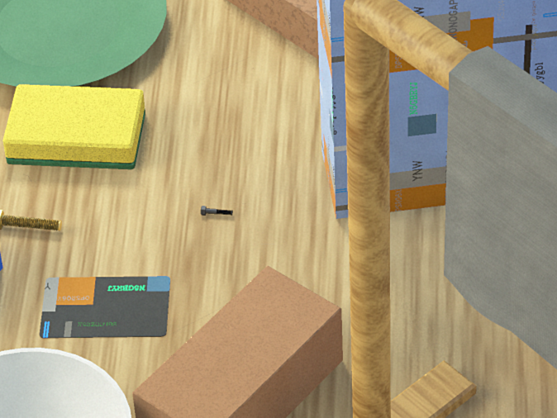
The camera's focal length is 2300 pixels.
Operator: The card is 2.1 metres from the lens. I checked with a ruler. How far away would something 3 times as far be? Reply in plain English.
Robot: Going by the figure you gave, it's 6.3 metres.
